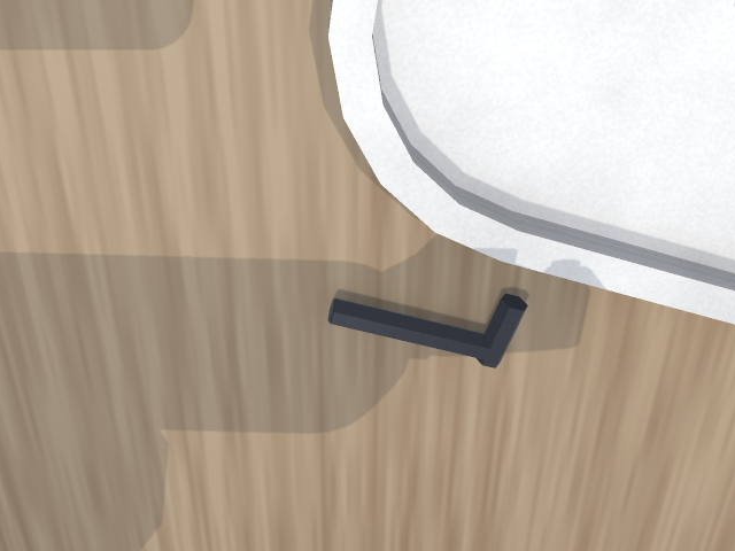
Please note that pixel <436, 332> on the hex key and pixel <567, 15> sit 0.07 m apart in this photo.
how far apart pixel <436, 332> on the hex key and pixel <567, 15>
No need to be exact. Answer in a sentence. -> Measured in 3D, the distance from pixel <436, 332> on the hex key to pixel <567, 15> is 0.07 m.
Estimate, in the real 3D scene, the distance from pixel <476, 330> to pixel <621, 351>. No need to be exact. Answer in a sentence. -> Measured in 3D, the distance from pixel <476, 330> to pixel <621, 351> is 0.03 m.
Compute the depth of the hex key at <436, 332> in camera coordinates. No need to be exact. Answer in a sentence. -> The distance from the camera to the hex key at <436, 332> is 0.19 m.
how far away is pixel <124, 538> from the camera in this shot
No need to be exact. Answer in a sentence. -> Relative to the camera, pixel <124, 538> sits at a depth of 0.23 m.
